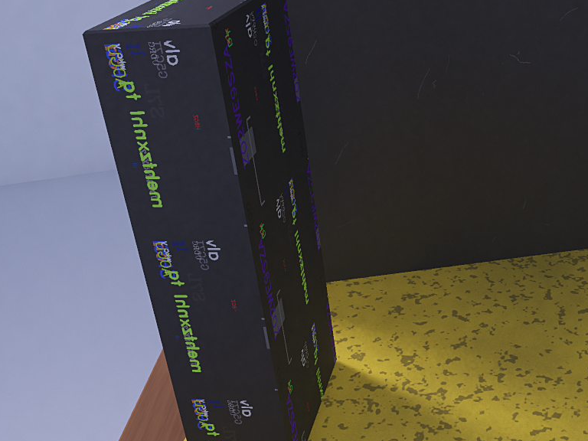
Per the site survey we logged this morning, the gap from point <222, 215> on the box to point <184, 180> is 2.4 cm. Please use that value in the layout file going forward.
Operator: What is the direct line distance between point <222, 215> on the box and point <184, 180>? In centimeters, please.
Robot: 2.4 cm.
